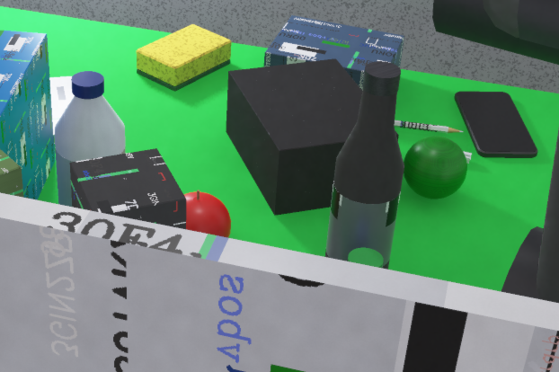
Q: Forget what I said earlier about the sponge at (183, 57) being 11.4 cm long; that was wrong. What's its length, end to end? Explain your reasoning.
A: Distance ~ 135.8 cm
Endpoints: (143, 76), (225, 38)
Size in pixels = sqrt((225 - 143)**2 + (76 - 38)**2) = 90 px
Focal length ~ 1080 px
True size = distance * size in pixels / focal length = 135.8 * 90 / 1080 = 11.3 cm
